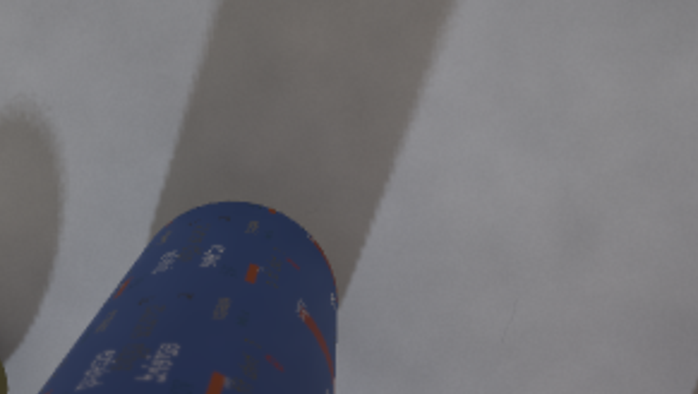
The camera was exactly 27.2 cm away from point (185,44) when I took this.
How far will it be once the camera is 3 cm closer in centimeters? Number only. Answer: 24.2
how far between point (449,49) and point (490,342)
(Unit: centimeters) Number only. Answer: 8.2
